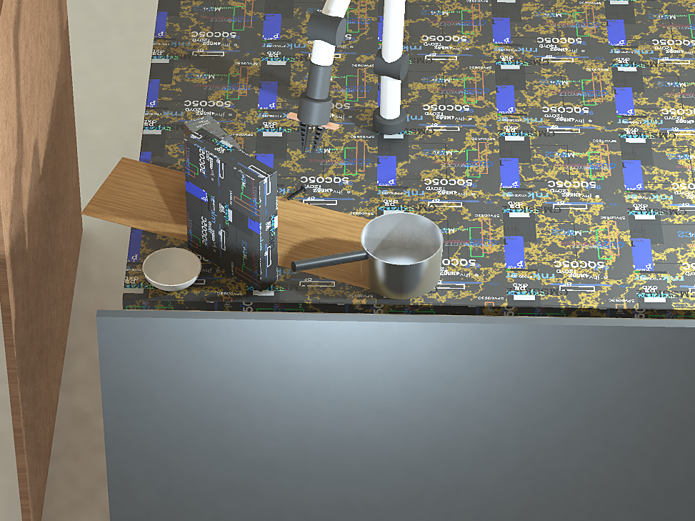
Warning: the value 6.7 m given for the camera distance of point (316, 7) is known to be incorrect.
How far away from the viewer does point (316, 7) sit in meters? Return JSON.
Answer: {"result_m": 6.06}
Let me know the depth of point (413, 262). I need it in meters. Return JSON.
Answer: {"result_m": 5.35}
